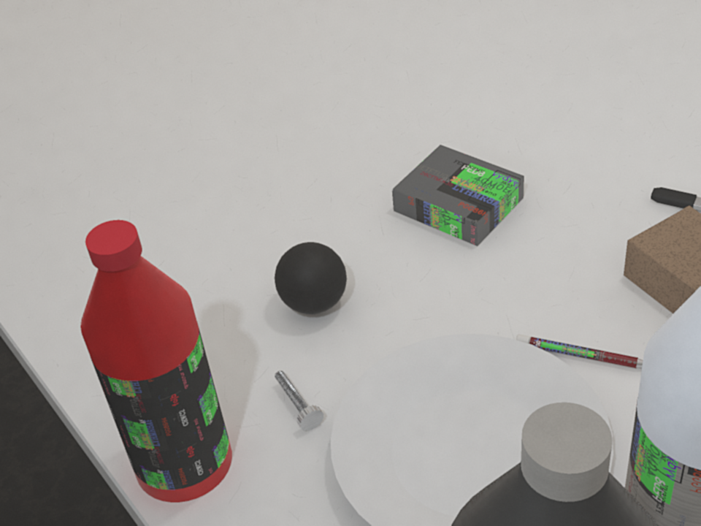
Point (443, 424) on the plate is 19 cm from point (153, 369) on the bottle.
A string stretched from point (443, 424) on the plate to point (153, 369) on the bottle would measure 19 cm.
